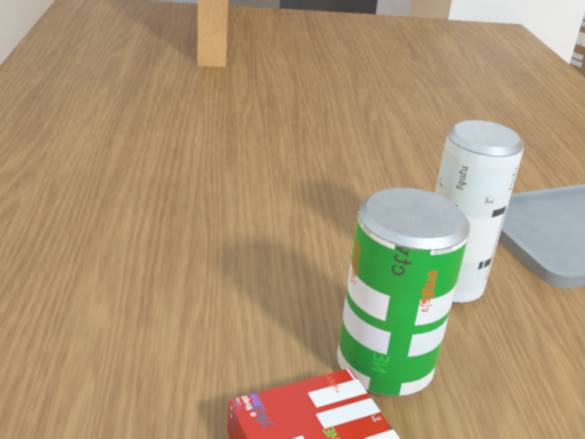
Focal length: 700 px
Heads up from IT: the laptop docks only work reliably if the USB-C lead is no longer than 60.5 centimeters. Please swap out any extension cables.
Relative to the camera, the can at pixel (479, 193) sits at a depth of 48.6 centimeters.
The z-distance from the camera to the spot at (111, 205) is 62.5 centimeters.
